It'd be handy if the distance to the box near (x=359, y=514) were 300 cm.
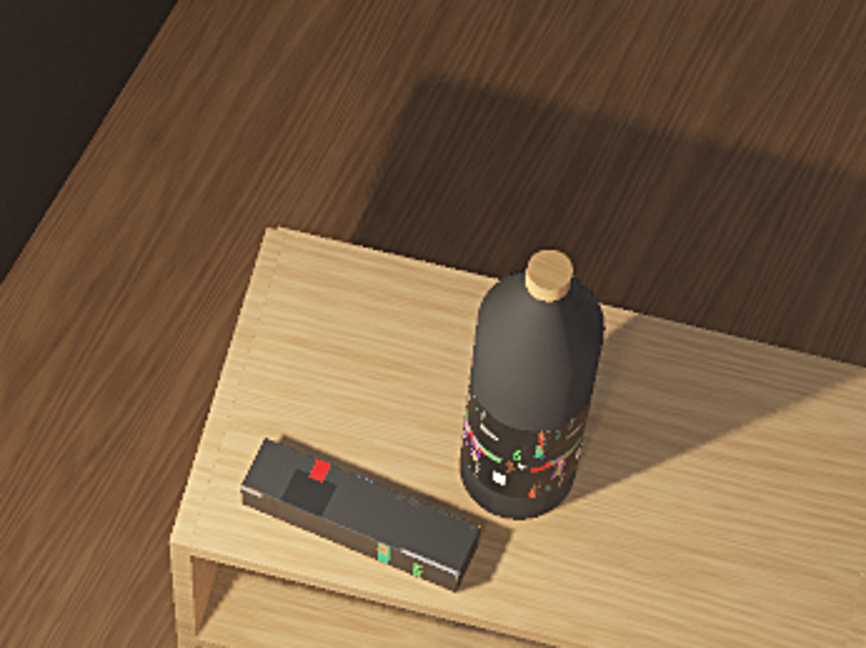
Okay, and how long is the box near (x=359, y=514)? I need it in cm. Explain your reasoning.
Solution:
Distance ~ 230.7 cm
Edges: (248, 468), (469, 560)
Size in the image = sqrt((469 - 248)**2 + (560 - 468)**2) = 239 px
Focal length ~ 3140 px
Actual size = distance * size in the image / focal length = 230.7 * 239 / 3140 = 17.6 cm
